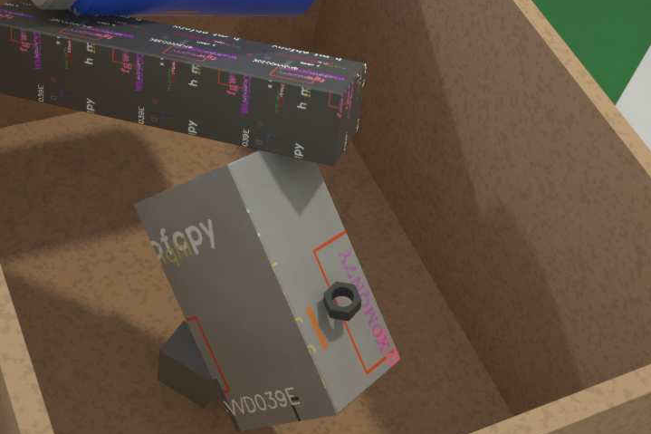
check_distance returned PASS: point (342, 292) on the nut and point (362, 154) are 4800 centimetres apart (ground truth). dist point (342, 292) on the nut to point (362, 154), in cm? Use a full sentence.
I think there's been a mix-up: it looks like 25 centimetres, not 4800 centimetres.
